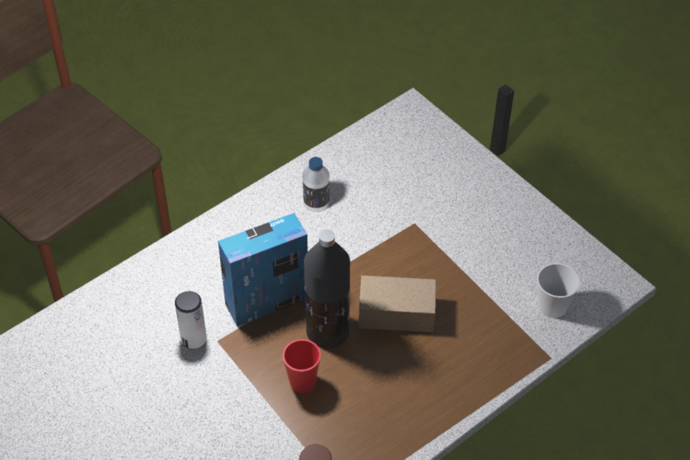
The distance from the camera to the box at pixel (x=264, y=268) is 2.5 m.
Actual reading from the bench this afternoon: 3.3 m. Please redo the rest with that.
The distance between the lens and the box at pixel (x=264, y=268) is 3.3 m.
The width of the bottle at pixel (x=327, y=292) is 0.1 m.
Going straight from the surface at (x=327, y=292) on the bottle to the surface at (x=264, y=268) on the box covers 0.2 m.
